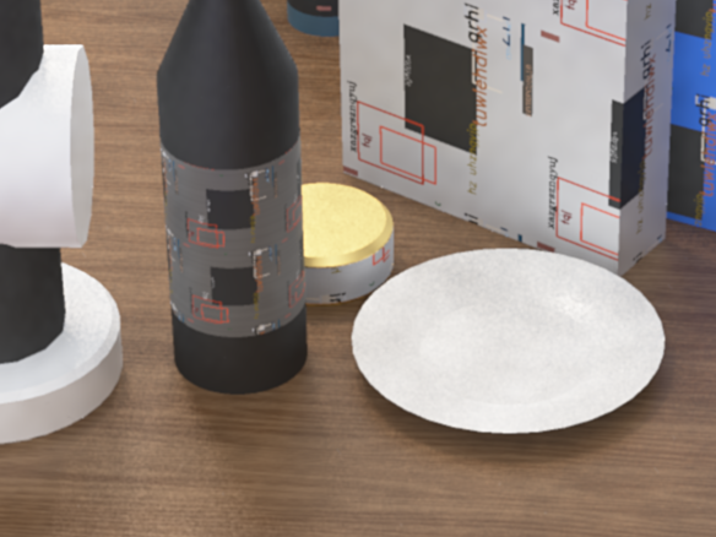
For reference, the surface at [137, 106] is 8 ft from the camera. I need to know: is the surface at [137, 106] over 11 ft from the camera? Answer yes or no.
No.

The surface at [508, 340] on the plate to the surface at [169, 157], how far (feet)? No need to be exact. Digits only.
1

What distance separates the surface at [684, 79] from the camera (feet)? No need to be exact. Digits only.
7

